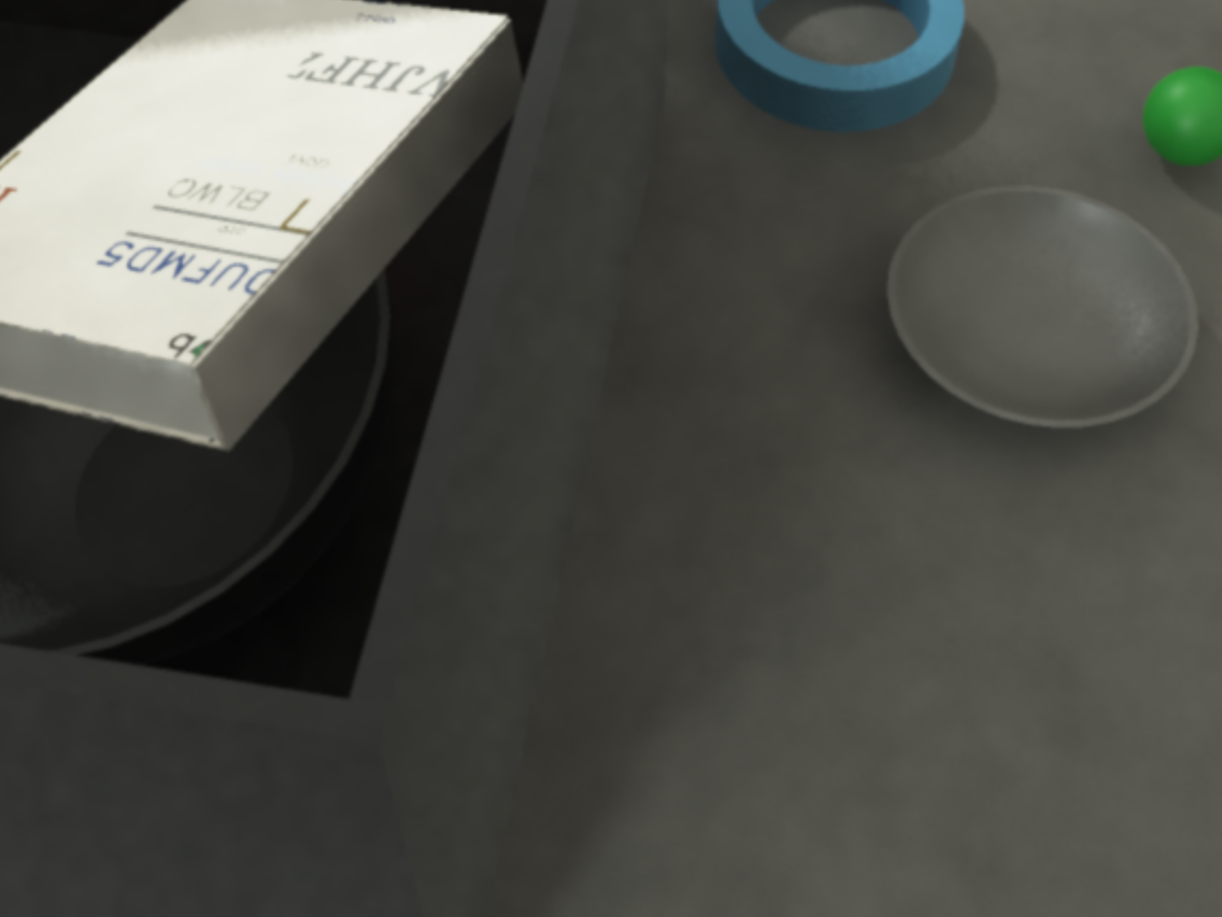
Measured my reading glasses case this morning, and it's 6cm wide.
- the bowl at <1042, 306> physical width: 11cm
